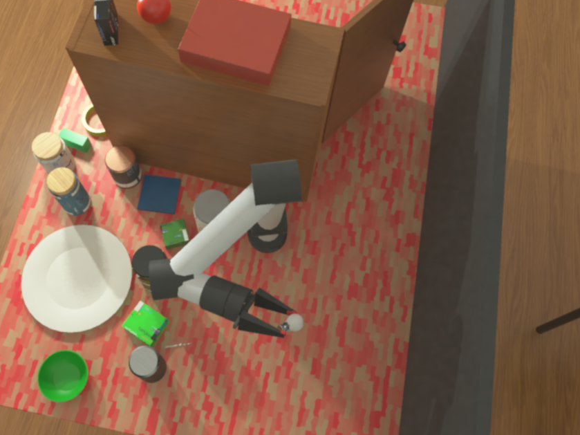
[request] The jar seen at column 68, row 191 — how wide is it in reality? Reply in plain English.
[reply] Maybe 6.6 cm.
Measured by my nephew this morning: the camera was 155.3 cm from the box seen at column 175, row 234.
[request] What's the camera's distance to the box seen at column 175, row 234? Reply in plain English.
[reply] Depth: 155.3 cm.
